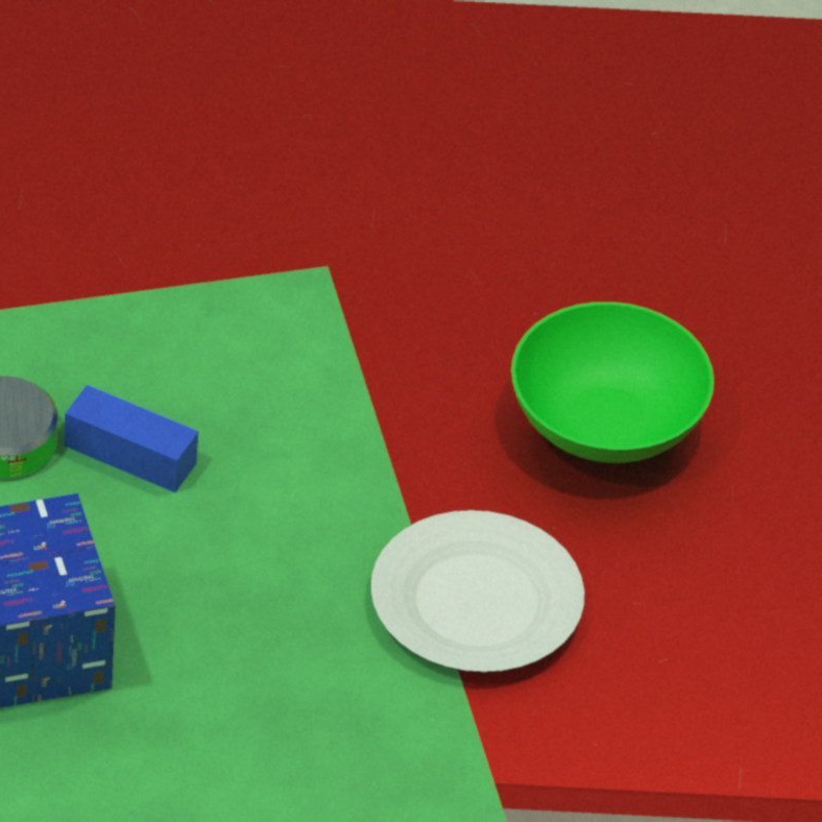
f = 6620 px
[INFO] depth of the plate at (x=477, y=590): 16.7 feet
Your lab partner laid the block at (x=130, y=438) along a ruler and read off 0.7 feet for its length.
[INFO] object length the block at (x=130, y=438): 0.7 feet
